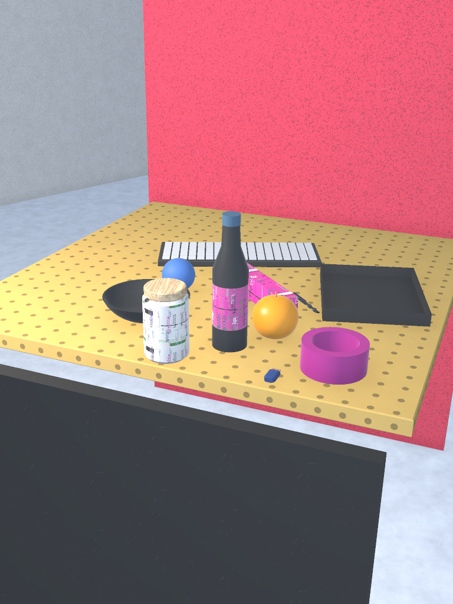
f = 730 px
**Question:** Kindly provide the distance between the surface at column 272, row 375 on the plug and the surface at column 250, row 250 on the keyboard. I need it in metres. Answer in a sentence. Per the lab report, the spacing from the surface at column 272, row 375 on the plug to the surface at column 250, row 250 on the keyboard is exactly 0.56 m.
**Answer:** Measured in 3D, the distance from the surface at column 272, row 375 on the plug to the surface at column 250, row 250 on the keyboard is 0.56 m.

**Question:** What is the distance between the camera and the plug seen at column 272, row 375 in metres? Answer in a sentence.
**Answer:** The range from the camera to the plug seen at column 272, row 375 is 1.122 m.

